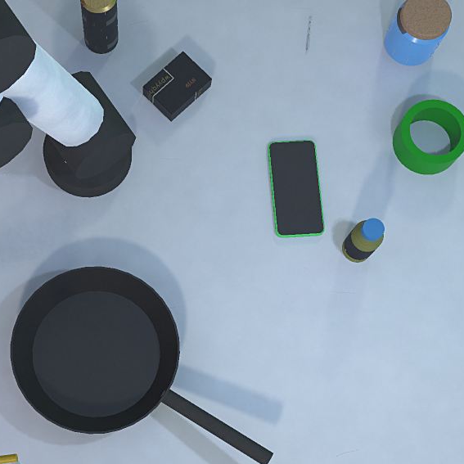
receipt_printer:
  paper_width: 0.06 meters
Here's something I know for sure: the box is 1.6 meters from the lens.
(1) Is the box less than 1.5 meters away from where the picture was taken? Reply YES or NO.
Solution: NO
